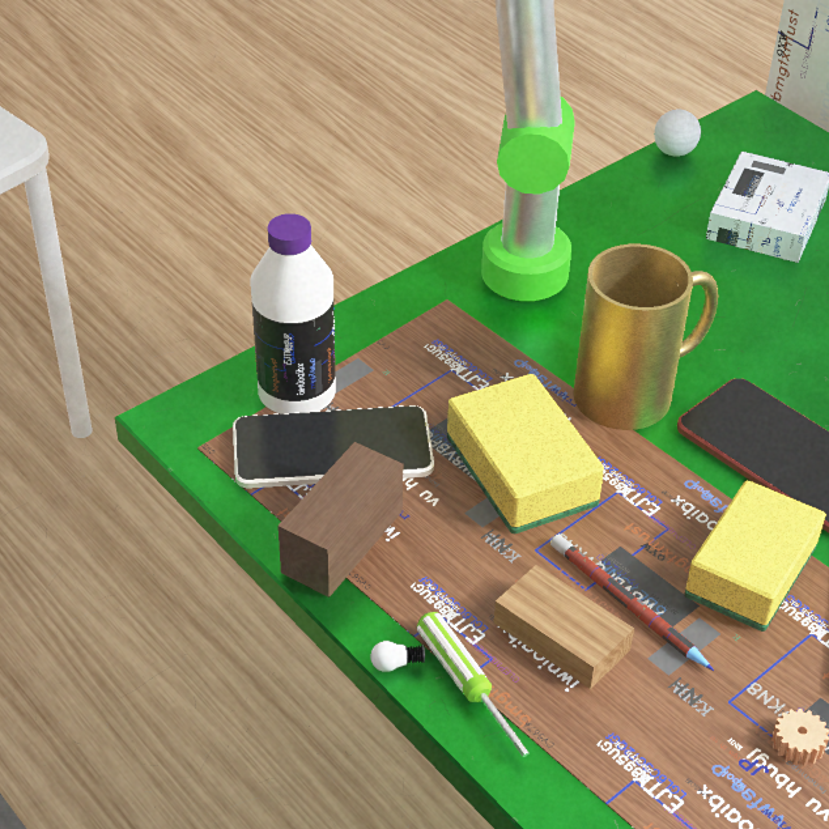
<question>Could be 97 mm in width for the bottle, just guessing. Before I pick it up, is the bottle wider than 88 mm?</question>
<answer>no</answer>
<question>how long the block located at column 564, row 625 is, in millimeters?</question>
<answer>Probably 85 mm.</answer>
